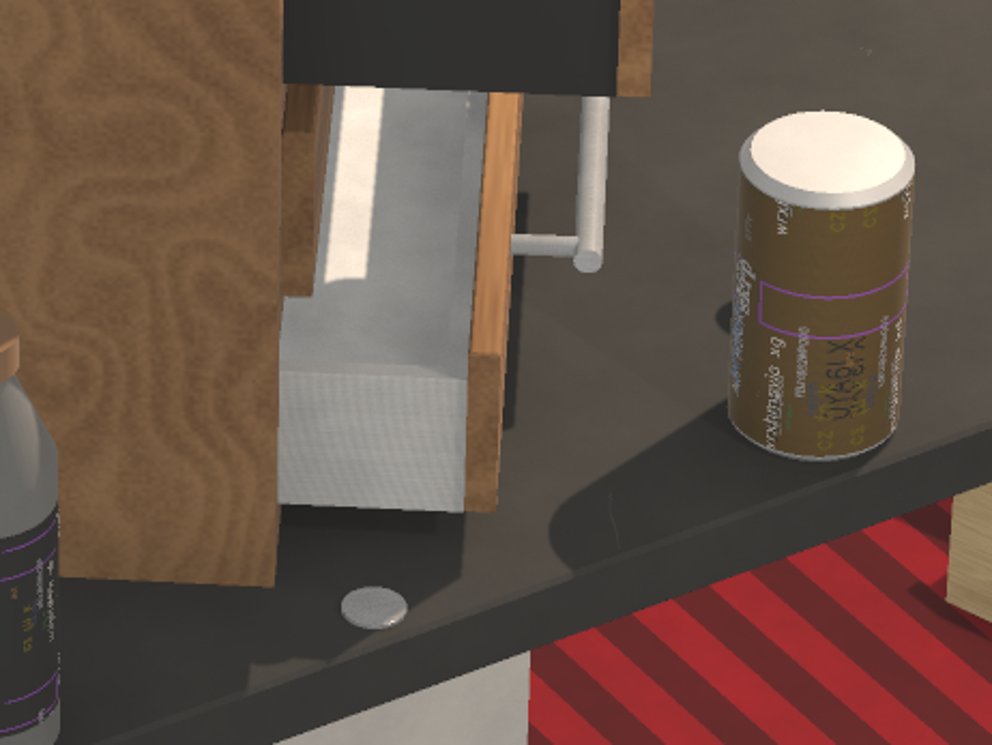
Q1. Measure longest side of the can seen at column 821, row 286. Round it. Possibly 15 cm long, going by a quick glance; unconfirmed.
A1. approximately 13 cm

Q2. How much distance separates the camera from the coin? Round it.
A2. approximately 269 cm

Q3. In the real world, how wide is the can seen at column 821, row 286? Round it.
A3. approximately 6 cm

